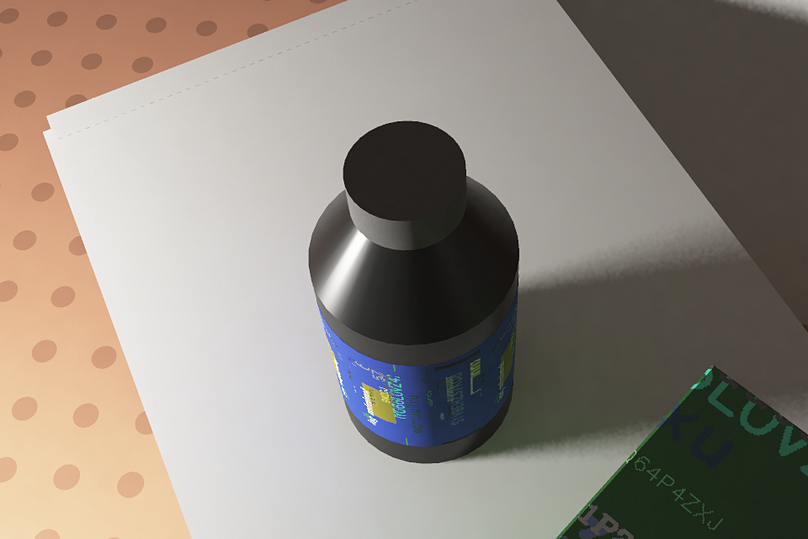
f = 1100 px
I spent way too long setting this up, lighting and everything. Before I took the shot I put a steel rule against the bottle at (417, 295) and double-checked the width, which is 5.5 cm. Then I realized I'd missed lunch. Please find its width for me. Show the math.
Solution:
True size ≈ 5.5 cm (from the question)
Answer: 5.5 cm
